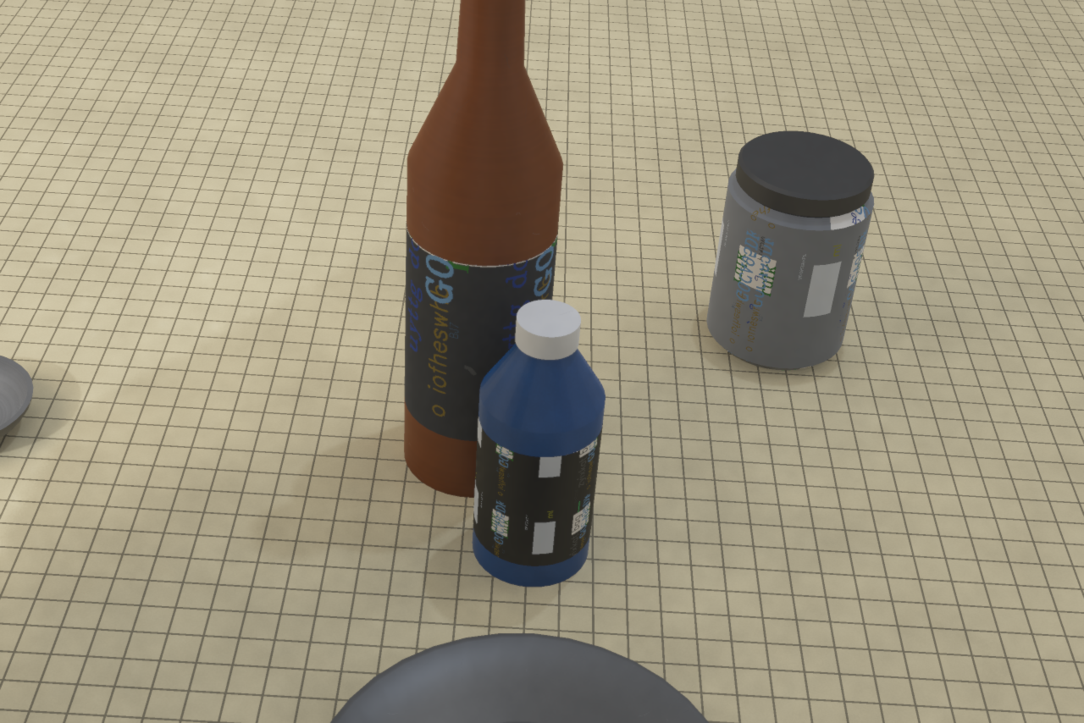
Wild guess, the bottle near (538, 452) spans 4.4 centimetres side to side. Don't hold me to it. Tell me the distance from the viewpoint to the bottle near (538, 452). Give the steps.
Actual size ≈ 6.0 cm
Opposite edges: (476, 440), (600, 447)
Size in pixels = √((600 - 476)² + (447 - 440)²) = 124 px
Focal length ≈ 1500 px
Depth = focal length × actual size / size in pixels = 1500 × 6.0 / 124 = 72.6 cm
